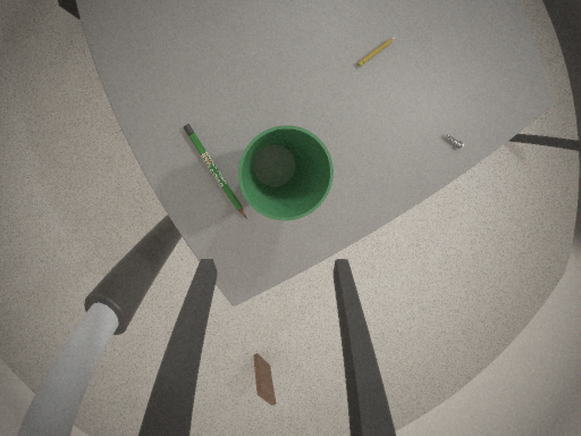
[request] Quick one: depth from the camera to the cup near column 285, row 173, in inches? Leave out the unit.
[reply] 12.2
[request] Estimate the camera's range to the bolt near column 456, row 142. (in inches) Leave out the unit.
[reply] 13.2
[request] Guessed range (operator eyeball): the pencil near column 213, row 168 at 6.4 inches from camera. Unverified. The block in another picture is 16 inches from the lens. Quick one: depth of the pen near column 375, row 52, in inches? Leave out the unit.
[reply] 11
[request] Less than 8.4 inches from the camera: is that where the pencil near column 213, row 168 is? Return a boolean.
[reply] False
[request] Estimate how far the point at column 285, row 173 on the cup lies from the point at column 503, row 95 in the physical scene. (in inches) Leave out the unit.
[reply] 20.5
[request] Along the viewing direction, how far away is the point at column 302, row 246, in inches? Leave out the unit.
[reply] 13.7
